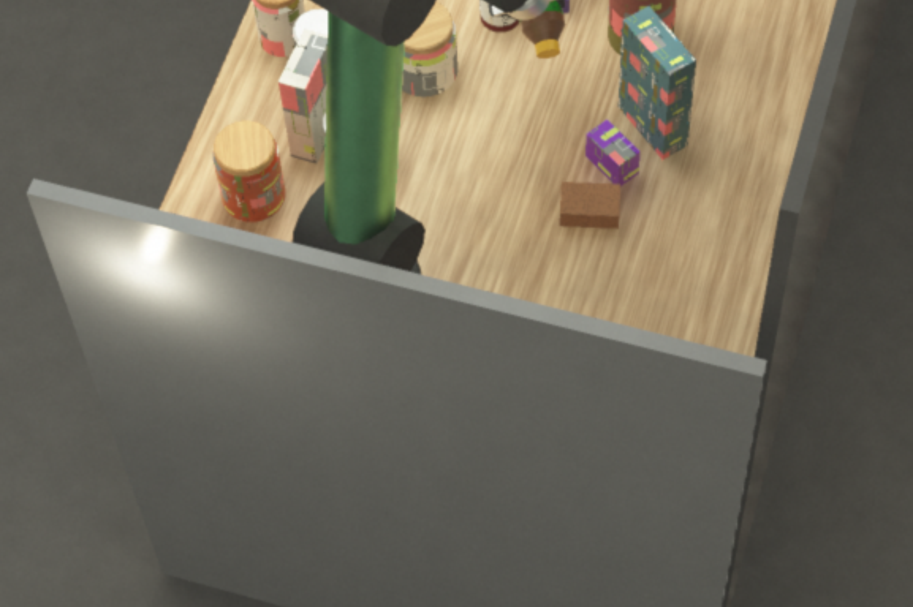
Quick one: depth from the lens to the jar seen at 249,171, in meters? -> 2.79 m
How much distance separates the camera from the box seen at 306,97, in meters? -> 2.8 m
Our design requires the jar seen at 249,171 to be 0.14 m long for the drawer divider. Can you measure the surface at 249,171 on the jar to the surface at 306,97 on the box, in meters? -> 0.12 m
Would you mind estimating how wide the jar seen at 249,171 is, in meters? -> 0.08 m
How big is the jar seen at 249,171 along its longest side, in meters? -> 0.13 m
